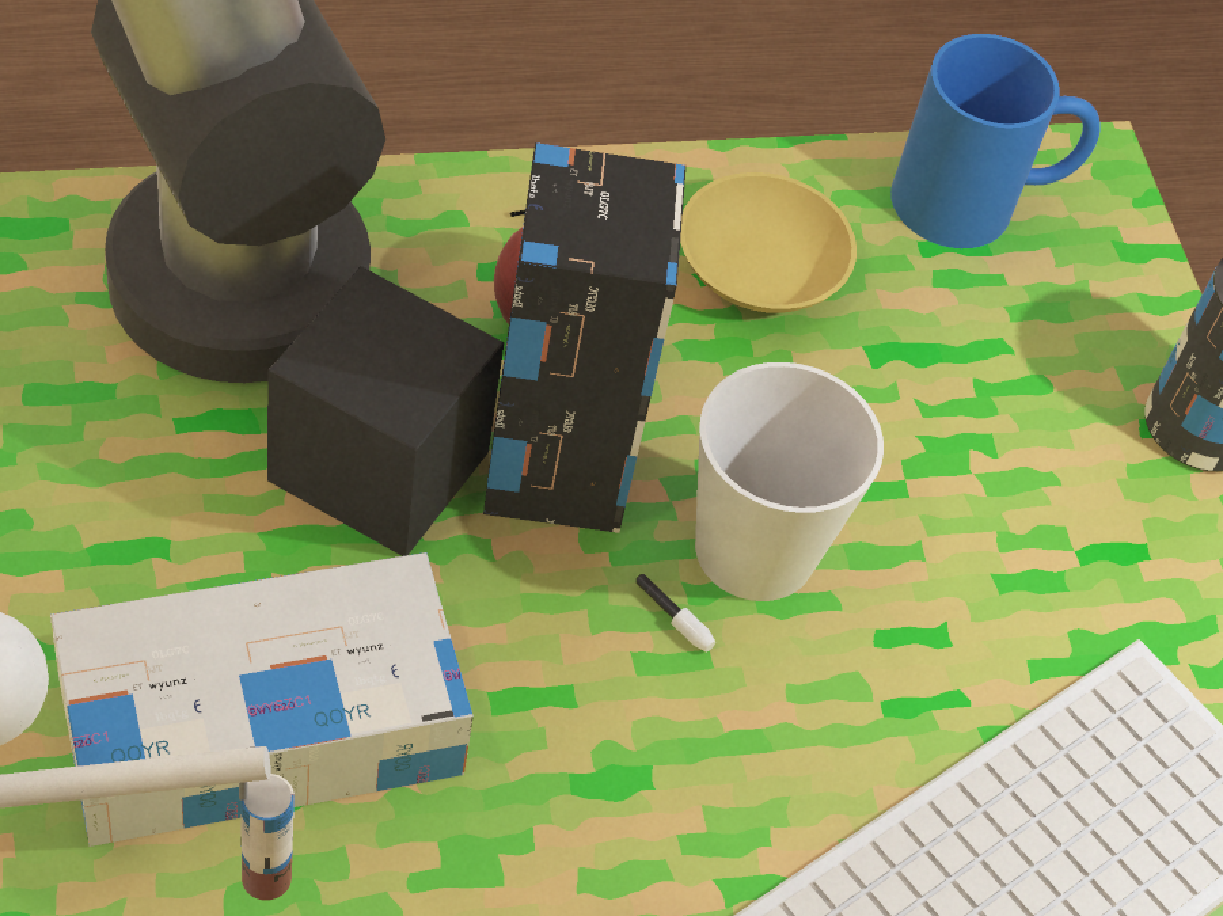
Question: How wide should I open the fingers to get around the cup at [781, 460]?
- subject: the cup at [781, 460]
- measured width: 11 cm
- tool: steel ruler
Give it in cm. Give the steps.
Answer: Actual size ≈ 11.0 cm (from the question)
No estimate is needed, so the answer is 11.0 cm.
